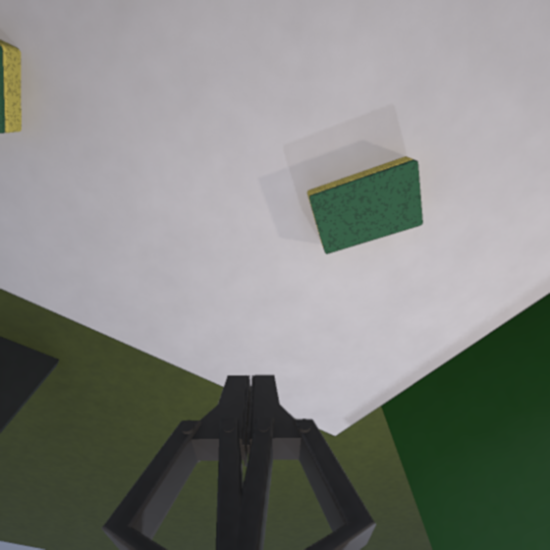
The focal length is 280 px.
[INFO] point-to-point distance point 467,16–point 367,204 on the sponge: 6.5 inches
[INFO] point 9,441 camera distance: 72.2 inches
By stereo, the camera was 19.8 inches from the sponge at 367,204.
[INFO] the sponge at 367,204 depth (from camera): 19.8 inches
